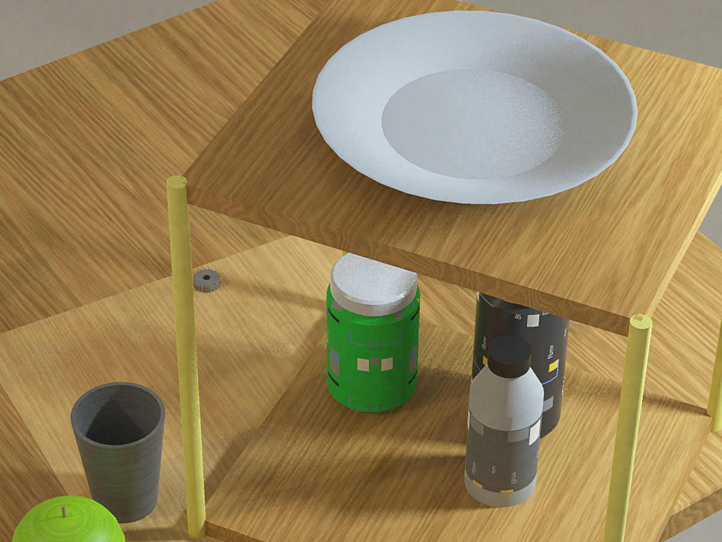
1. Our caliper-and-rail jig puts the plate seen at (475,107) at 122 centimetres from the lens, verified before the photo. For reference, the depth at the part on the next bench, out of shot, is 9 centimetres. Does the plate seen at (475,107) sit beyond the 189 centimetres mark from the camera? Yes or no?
no
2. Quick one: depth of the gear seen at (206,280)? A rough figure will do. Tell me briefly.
Depth: 153 centimetres.
